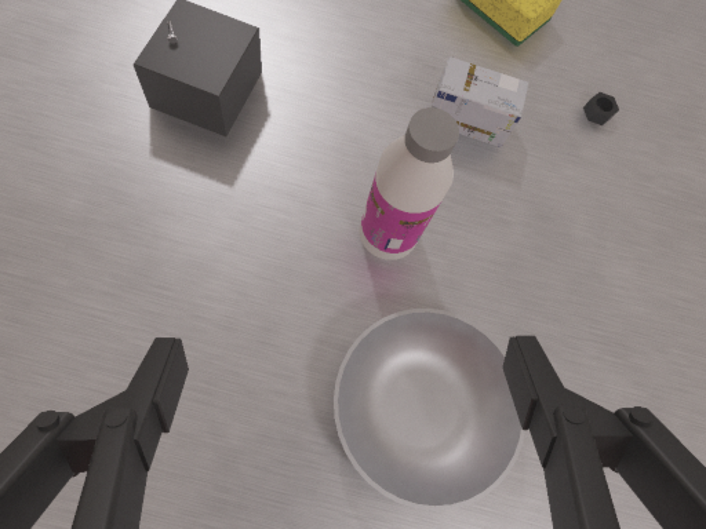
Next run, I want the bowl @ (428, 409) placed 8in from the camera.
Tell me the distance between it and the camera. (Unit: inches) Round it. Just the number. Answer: 16
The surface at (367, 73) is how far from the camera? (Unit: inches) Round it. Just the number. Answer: 20
